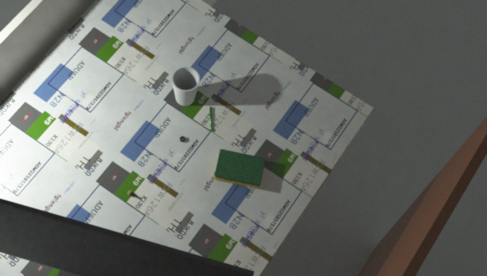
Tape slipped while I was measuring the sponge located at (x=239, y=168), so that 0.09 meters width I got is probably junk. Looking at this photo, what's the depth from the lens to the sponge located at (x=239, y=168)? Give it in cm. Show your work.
Physical span ≈ 7.7 cm
Edge pixels: (236, 183), (242, 153)
Apparent span = √((242 - 236)² + (183 - 153)²) = 31 px
Focal length ≈ 780 px
Depth = focal length × physical span / apparent span = 780 × 7.7 / 31 = 193.7 cm
